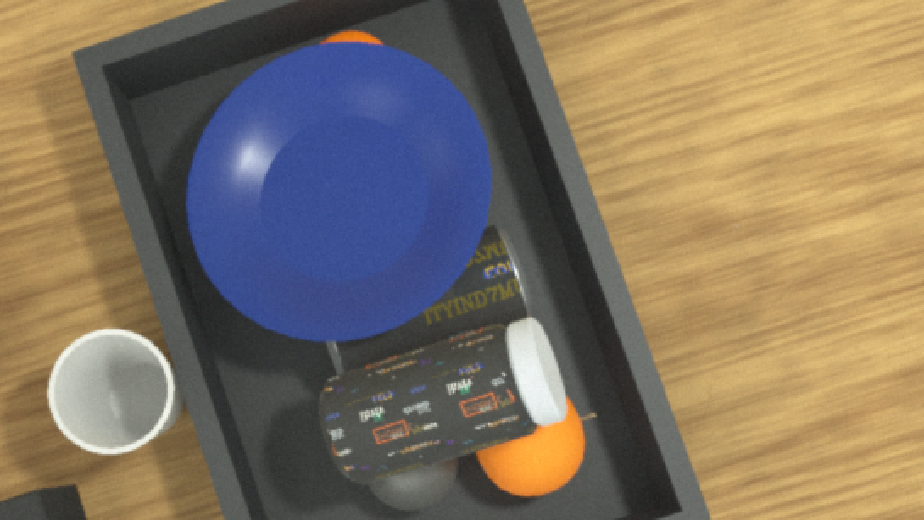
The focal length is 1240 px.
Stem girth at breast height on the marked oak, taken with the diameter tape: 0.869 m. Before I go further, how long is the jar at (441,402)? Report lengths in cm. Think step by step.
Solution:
Depth ≈ 67.0 cm
Edges: (324, 439), (557, 365)
Size in pixels = √((557 - 324)² + (439 - 365)²) = 244 px
Real size = depth · size in pixels / focal length = 67.0 · 244 / 1240 = 13.2 cm
